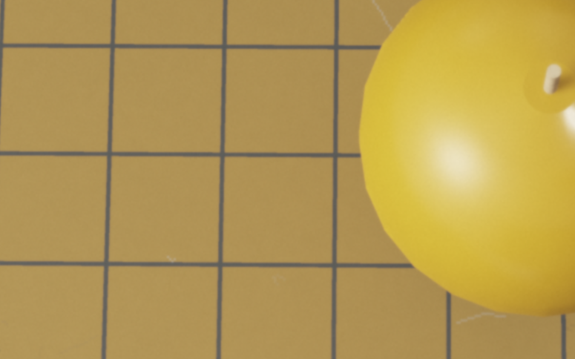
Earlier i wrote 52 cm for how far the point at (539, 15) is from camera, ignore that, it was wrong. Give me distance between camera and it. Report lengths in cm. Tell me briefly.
Roughly 54.3 cm.
